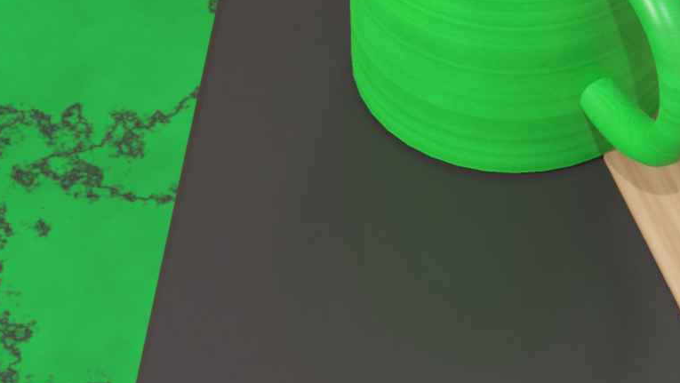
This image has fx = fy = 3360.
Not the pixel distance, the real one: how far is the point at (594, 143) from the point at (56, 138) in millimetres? 1332 mm
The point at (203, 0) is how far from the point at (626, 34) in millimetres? 1422 mm
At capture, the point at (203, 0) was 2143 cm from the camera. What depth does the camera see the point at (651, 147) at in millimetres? 713 mm
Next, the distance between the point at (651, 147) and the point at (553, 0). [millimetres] 38 mm
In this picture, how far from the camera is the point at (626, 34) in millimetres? 731 mm
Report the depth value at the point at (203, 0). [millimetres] 2143 cm can't be right. It looks like about 2143 mm.
